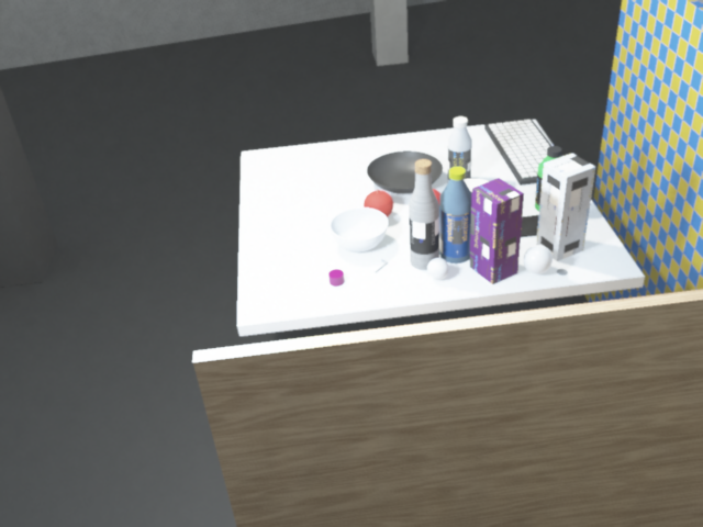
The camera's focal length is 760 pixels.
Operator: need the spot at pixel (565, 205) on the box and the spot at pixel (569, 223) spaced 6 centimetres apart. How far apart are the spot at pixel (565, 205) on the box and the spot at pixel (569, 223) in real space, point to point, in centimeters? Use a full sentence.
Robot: The direct distance between the spot at pixel (565, 205) on the box and the spot at pixel (569, 223) works out to 5 centimetres.
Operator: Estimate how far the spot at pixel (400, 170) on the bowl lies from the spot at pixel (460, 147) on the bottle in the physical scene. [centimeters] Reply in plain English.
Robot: Straight-line distance, the spot at pixel (460, 147) on the bottle to the spot at pixel (400, 170) on the bowl: 19 centimetres.
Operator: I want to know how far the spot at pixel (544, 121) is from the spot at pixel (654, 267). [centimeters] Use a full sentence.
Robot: The Euclidean distance from the spot at pixel (544, 121) to the spot at pixel (654, 267) measures 163 centimetres.
